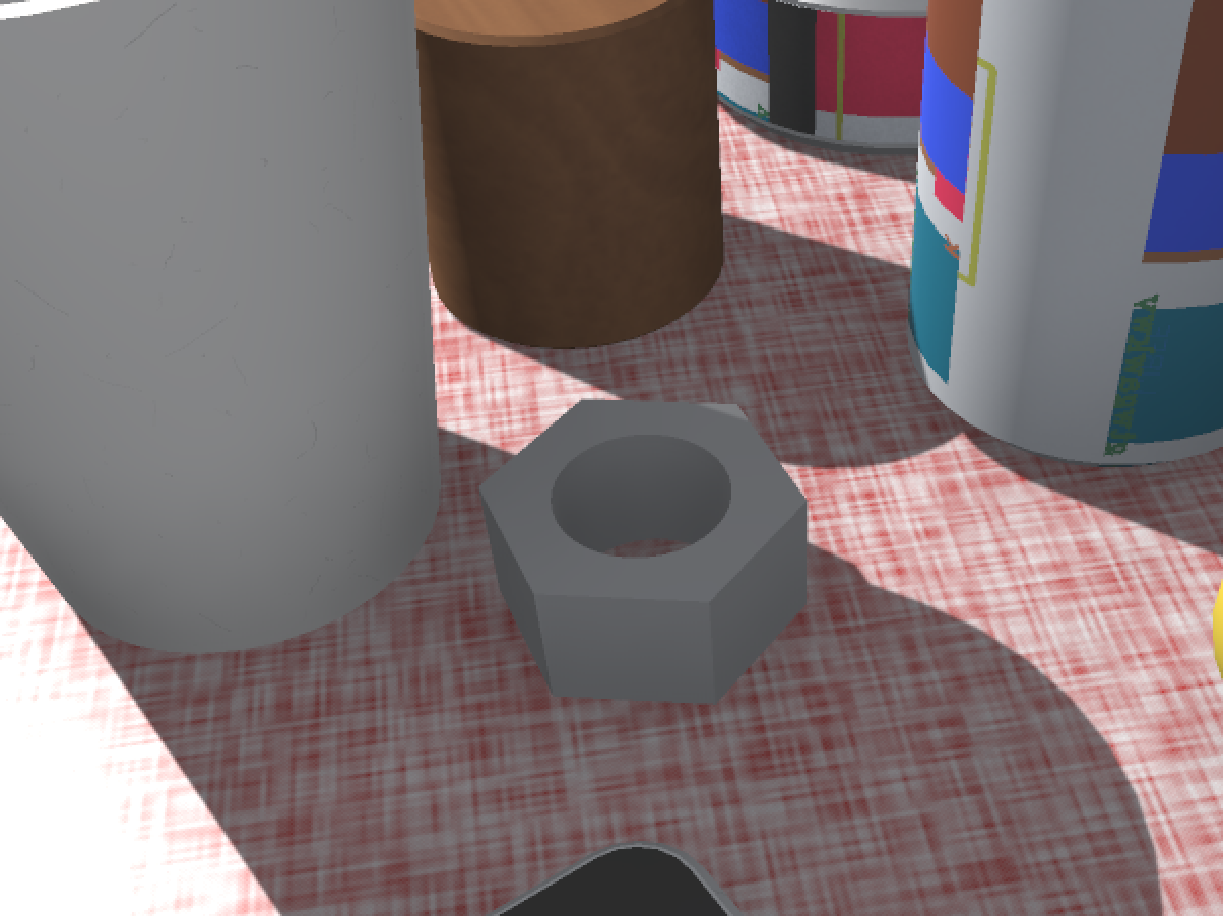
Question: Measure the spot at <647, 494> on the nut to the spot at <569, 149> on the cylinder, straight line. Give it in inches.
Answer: I get 2.2 in.

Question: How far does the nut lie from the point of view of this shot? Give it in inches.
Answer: Roughly 8.7 in from the viewpoint.

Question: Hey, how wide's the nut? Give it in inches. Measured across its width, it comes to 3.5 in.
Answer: 3.5 in

